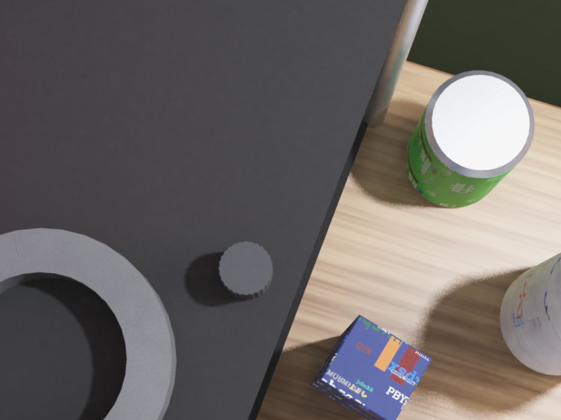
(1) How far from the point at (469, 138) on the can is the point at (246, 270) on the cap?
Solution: About 9.7 inches.
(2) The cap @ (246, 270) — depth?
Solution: About 21.1 inches.
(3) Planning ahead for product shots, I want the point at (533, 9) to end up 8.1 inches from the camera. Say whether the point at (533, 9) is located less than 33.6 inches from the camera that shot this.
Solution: No.
